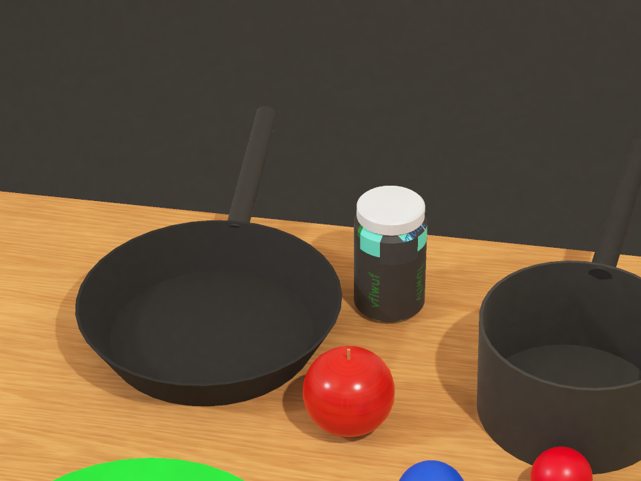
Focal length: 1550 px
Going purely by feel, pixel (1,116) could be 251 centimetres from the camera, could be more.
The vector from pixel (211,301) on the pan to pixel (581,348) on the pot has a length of 35 centimetres.
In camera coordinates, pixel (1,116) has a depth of 329 centimetres.
